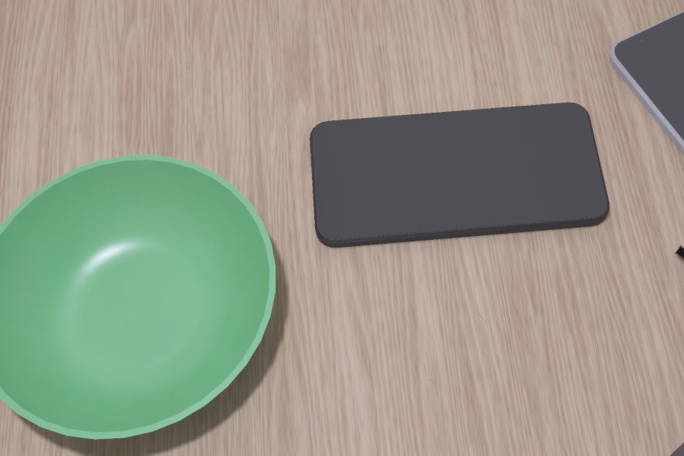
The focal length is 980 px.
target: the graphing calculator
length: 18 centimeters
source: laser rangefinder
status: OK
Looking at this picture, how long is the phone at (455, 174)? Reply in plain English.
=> The overall length of the phone at (455, 174) works out to 15.6 centimeters.
